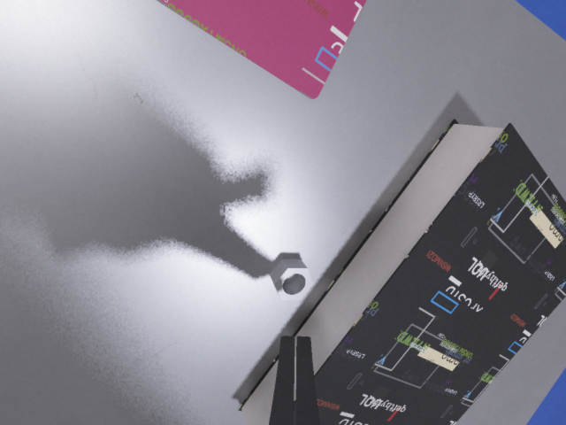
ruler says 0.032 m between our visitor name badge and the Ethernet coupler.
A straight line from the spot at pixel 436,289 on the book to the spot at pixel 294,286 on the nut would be 0.08 m long.
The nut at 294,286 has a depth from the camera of 0.16 m.
